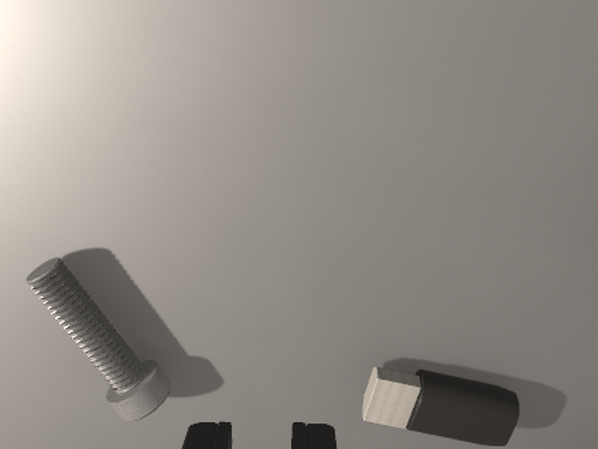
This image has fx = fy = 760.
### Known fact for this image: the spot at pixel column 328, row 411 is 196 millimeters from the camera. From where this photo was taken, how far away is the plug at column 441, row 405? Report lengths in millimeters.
179 millimeters

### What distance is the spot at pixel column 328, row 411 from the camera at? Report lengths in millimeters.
196 millimeters

